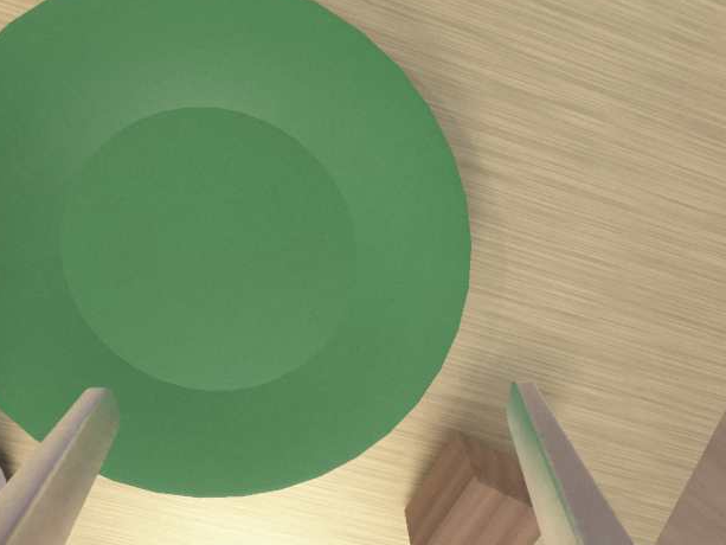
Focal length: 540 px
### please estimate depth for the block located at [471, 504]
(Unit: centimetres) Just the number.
22.4

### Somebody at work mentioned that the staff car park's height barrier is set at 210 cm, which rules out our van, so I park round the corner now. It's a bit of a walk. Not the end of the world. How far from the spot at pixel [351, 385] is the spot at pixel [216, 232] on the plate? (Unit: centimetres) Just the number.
8.6

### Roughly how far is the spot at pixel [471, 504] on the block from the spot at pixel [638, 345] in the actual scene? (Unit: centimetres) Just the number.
10.5

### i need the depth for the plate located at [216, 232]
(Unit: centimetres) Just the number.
22

